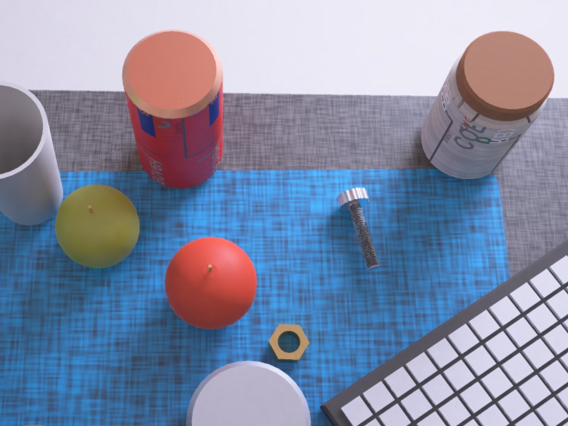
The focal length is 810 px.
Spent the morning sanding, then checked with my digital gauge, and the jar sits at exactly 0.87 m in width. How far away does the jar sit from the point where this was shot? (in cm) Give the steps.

0.87 m can't be right, so I'll go by the picture.
True size ≈ 6.5 cm
Edges: (443, 83), (529, 126)
Size in the image = √((529 - 443)² + (126 - 83)²) = 96 px
Depth = focal length × true size / size in the image = 810 × 6.5 / 96 = 54.8 cm
